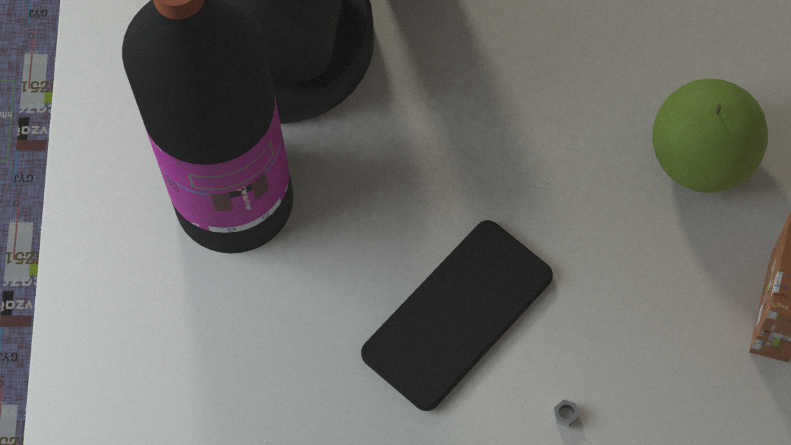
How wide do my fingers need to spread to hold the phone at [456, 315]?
0.07 m

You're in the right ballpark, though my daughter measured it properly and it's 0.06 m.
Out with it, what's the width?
0.06 m

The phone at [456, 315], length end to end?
0.12 m

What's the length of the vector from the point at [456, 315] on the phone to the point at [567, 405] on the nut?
0.09 m

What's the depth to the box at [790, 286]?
1.05 m

